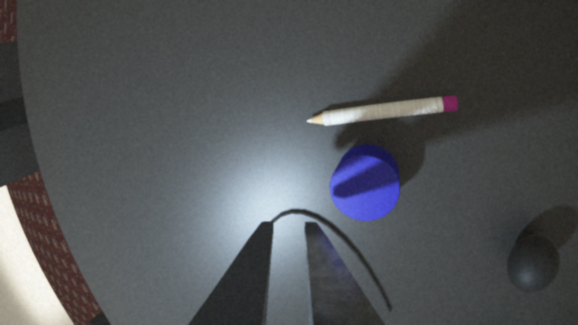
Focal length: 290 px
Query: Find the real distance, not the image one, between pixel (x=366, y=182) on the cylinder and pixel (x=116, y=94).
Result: 0.246 meters.
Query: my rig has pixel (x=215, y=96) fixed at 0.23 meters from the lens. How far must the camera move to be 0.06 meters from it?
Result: 0.17 meters.
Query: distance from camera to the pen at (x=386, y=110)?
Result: 0.179 meters.
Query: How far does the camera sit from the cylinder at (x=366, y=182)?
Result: 0.181 meters.
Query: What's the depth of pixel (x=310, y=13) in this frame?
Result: 0.184 meters.
